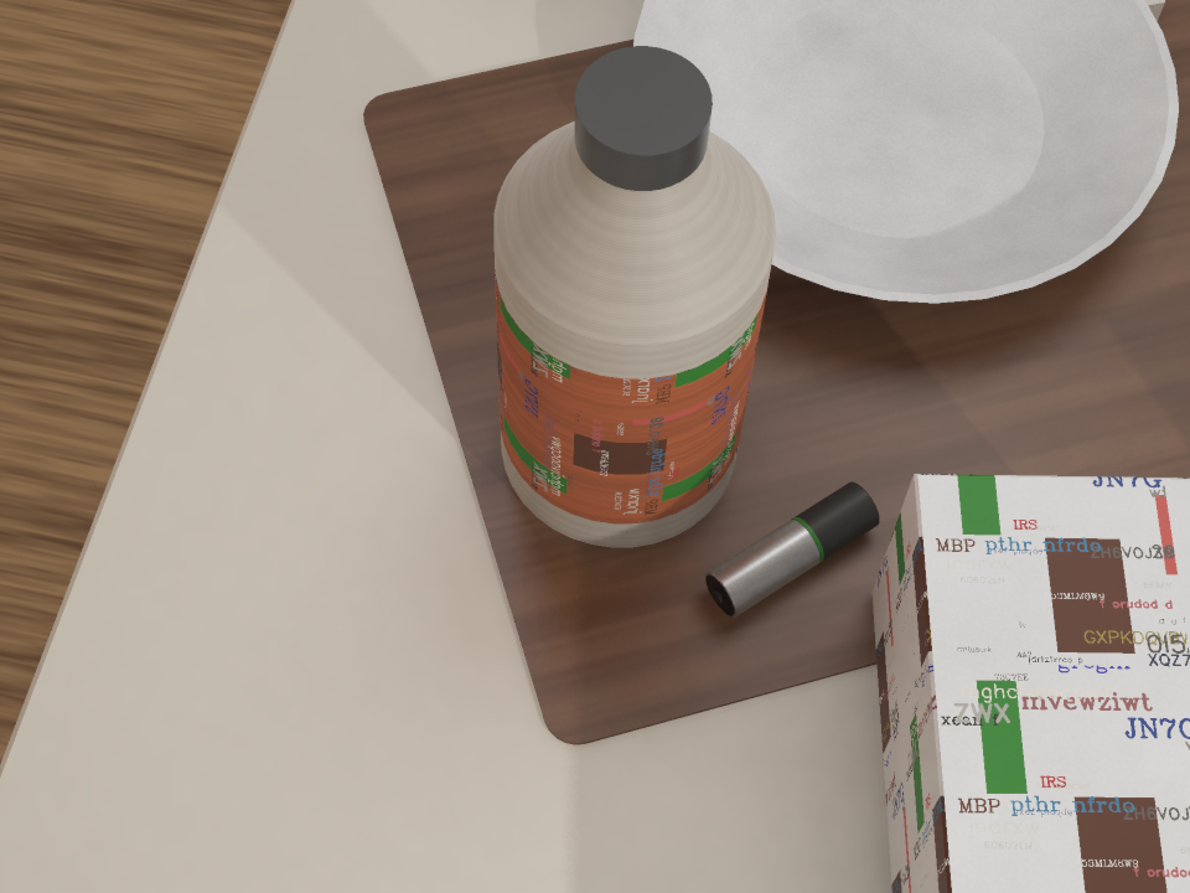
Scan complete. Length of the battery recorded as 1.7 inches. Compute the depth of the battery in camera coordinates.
That's 17.7 inches.
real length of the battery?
1.7 inches end to end.
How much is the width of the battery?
0.4 inches wide.
